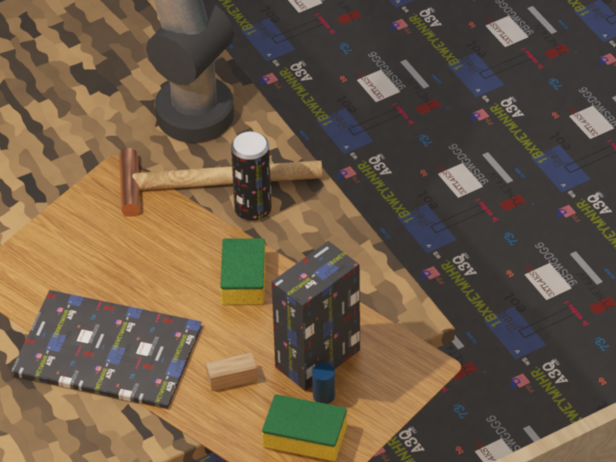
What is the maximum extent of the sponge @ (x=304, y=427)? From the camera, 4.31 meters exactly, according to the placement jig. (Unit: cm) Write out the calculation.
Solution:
Depth = 431.0 cm, as given
Opposite edges: (266, 419), (343, 435)
Apparent size = √((343 - 266)² + (435 - 419)²) = 79 px
Focal length ≈ 2760 px
True size = depth · apparent size / focal length = 431.0 · 79 / 2760 = 12.3 cm
